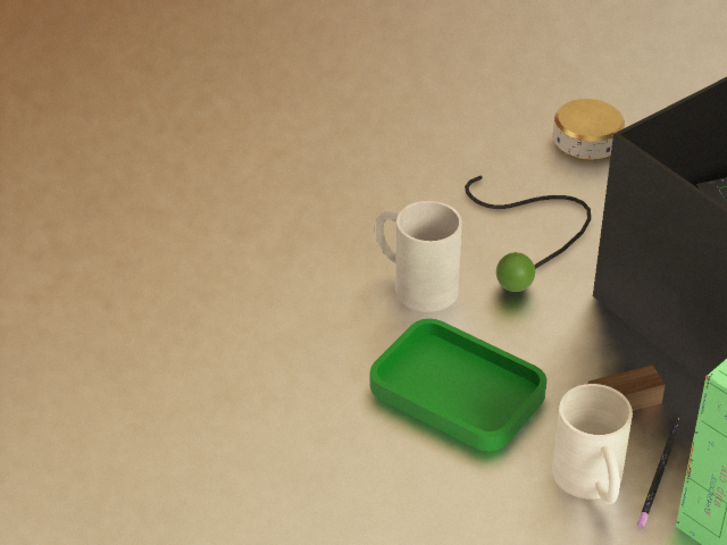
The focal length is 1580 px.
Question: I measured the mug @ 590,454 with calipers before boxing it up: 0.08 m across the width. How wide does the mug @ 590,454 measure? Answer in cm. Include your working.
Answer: True span = 8.0 cm (from the question)
Answer: 8.0 cm
